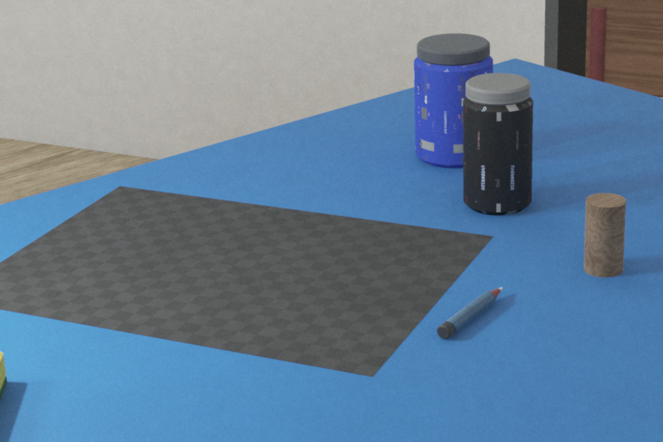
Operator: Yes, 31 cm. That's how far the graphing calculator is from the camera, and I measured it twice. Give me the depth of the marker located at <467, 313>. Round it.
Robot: The depth is 121 cm.
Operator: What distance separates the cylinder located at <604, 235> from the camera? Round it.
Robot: 127 cm.
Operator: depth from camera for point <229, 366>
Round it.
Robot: The camera is 116 cm from point <229, 366>.
